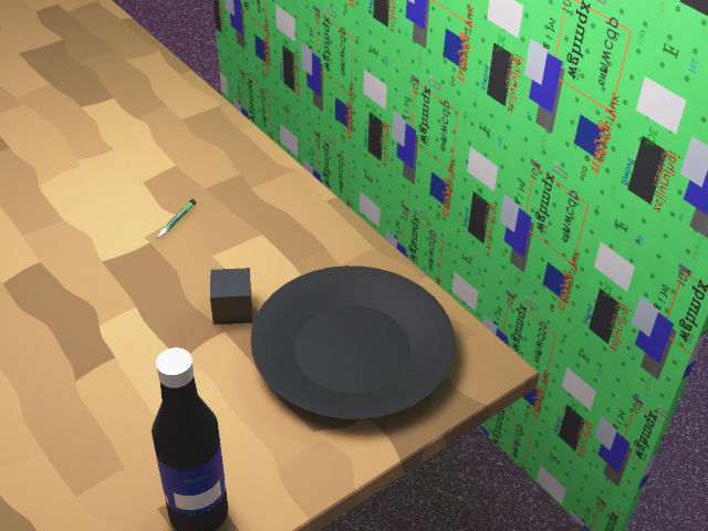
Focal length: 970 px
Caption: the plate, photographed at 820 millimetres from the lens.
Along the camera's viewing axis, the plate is 820 millimetres out.
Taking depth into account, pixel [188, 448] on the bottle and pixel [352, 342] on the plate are 233 millimetres apart.
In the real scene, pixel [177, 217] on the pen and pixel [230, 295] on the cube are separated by 148 millimetres, point to point.
